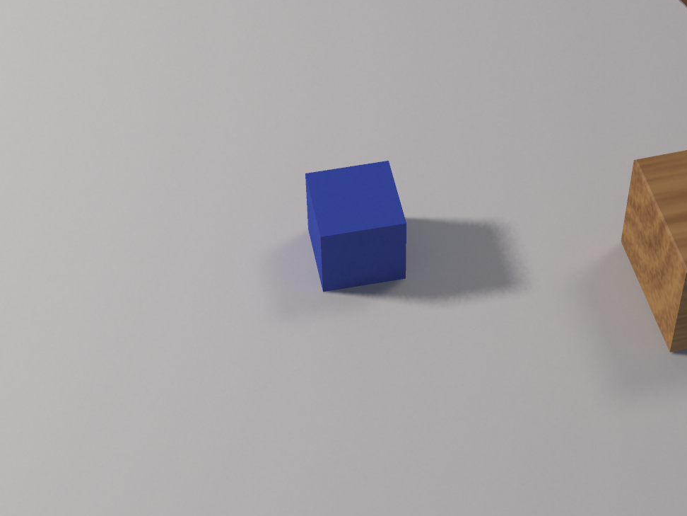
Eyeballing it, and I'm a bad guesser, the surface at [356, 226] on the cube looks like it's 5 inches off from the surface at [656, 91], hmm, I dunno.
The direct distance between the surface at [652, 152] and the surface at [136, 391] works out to 6 inches.
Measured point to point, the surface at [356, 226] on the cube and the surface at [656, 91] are 4 inches apart.
